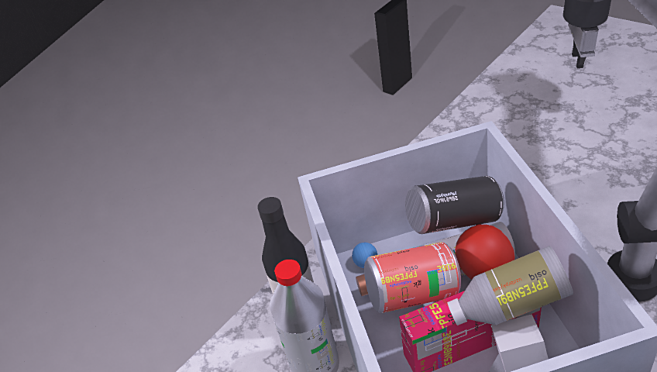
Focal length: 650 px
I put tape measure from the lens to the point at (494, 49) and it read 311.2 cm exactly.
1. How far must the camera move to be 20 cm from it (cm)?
291.2 cm.
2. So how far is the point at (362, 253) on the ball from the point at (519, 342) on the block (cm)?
34.3 cm.
